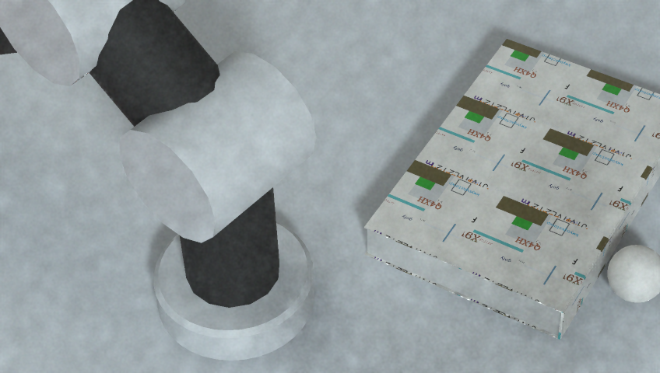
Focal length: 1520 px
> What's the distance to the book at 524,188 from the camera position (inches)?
46 inches.
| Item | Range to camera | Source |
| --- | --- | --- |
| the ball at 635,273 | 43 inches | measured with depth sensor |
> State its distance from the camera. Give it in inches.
43 inches.
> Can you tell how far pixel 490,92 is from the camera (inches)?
48 inches.
